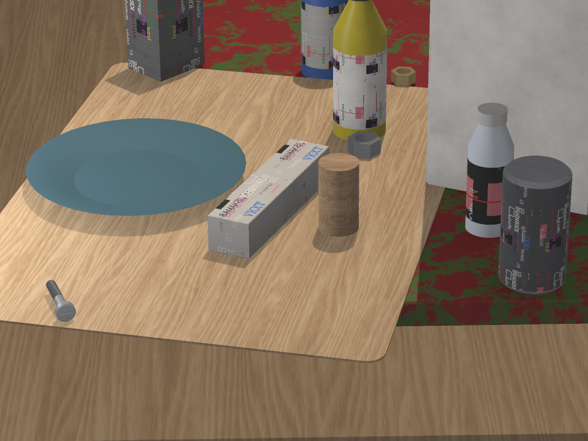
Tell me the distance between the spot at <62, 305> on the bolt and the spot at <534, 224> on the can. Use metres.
about 0.45 m

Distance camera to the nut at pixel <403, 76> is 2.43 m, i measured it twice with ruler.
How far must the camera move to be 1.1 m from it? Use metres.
1.33 m

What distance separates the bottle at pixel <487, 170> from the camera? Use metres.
about 2.07 m

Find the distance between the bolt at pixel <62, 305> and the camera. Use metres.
about 1.95 m

